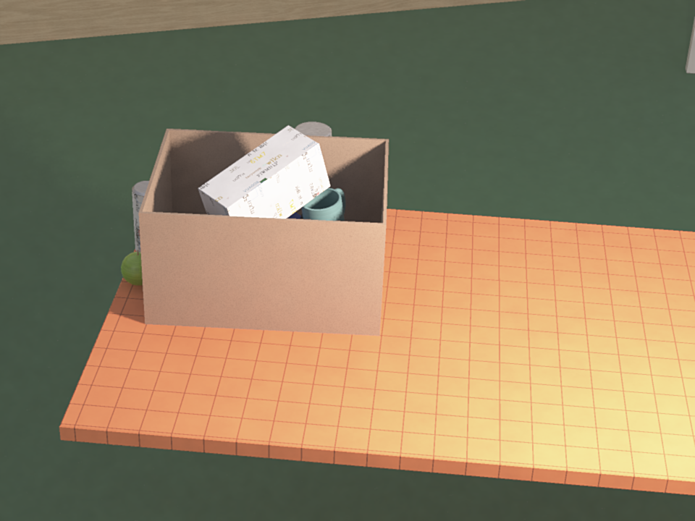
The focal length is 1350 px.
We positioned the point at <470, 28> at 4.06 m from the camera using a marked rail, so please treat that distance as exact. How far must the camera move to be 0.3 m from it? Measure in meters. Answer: 3.76 m
